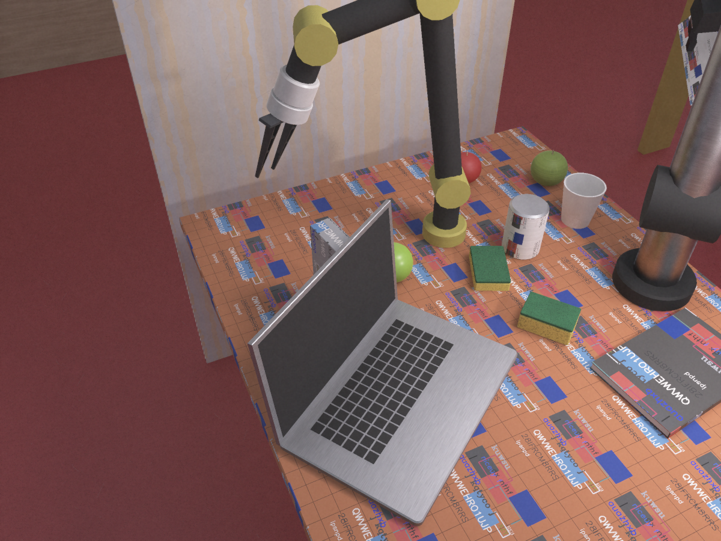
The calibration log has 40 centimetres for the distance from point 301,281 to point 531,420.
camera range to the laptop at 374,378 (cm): 87.2
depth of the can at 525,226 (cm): 100.5
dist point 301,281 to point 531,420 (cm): 40
